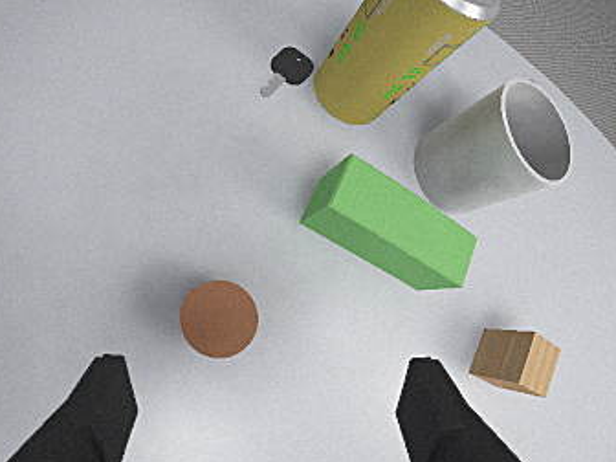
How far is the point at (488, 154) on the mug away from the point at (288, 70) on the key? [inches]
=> ~5.5 inches
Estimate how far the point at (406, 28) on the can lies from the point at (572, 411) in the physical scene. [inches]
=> ~14.5 inches
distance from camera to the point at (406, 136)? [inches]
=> ~11.1 inches
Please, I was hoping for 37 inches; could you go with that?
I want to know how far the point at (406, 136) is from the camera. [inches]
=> ~11.1 inches
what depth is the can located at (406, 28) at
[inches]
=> ~6.6 inches
